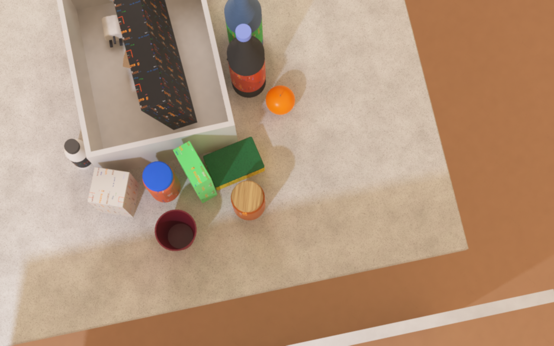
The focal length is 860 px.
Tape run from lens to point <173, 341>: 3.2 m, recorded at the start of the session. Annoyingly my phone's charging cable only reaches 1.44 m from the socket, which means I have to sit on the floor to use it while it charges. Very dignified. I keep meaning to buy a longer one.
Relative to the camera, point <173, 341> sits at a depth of 3.2 m.
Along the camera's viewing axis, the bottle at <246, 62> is 2.21 m out.
